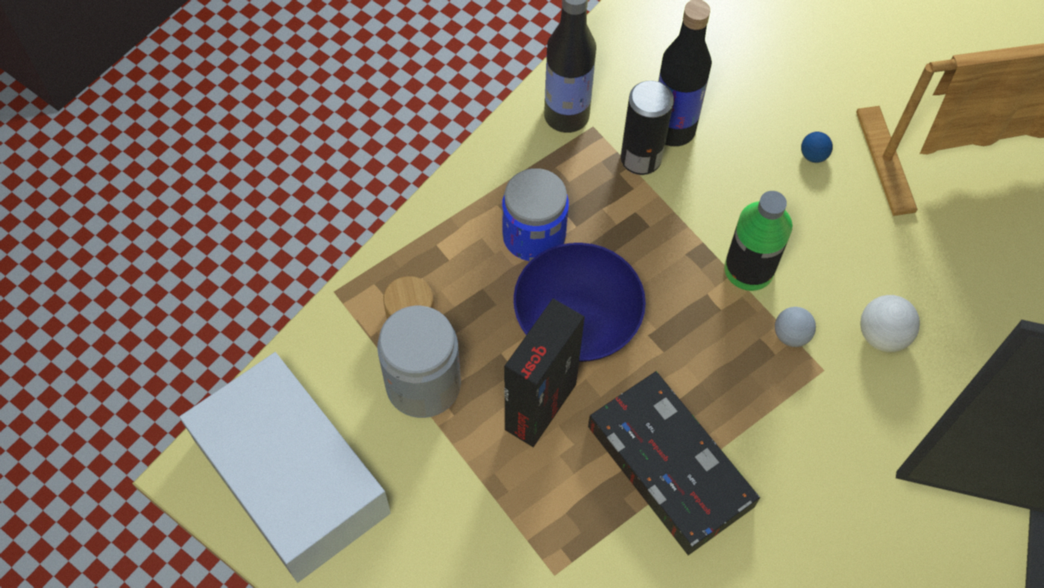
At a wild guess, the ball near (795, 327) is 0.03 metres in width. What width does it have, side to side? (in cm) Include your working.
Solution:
Distance from the camera ≈ 144.6 cm
Edge pixels: (775, 326), (815, 326)
Size in pixels = 815 − 775 = 40 px
Focal length ≈ 1250 px
Actual size = distance from the camera × size in pixels / focal length = 144.6 × 40 / 1250 = 4.6 cm
